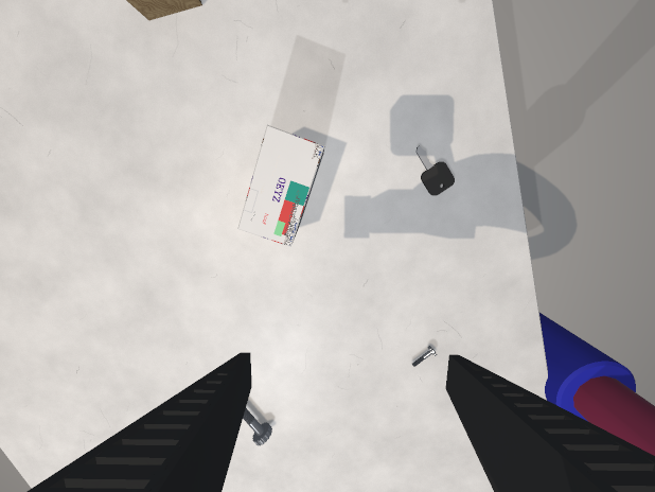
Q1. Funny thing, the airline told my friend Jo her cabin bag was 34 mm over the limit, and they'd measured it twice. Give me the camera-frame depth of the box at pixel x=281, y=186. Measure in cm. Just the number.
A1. 19.9

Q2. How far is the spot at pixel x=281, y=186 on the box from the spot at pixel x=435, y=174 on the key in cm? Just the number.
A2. 16

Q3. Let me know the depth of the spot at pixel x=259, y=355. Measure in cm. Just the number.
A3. 32.5

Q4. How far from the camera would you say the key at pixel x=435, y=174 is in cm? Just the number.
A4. 27.4

